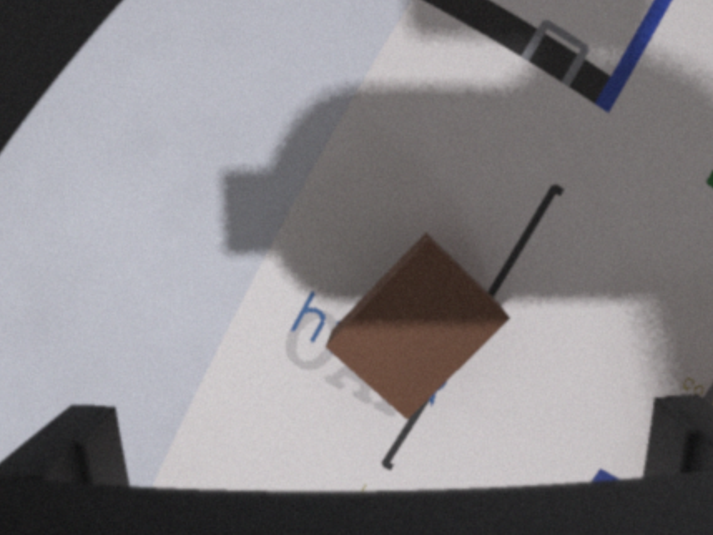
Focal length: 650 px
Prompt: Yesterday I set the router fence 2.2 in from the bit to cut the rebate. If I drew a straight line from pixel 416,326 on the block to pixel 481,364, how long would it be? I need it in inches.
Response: Around 1.6 in.

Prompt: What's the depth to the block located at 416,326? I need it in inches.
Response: It's roughly 8.6 in from the lens.

